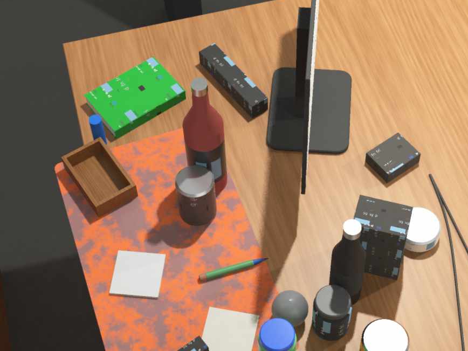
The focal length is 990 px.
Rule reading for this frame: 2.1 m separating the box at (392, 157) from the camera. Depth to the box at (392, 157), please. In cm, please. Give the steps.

Distance from the camera = 210.0 cm (as stated)
There's nothing to calculate: the depth is 210.0 cm.
